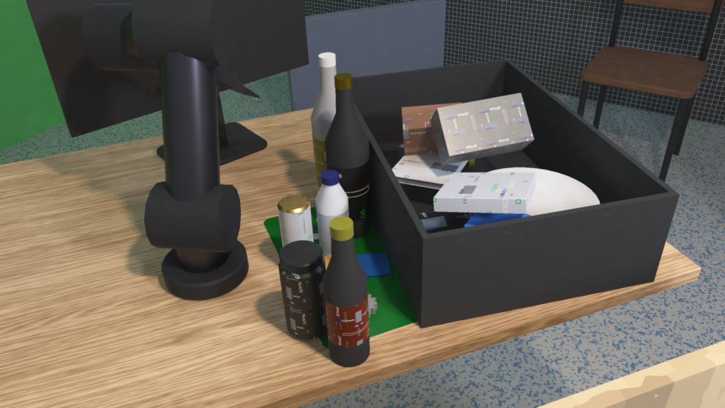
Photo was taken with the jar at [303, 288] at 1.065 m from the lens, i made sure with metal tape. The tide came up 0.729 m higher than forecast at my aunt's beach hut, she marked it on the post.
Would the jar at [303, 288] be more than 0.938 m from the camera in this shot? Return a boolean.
true
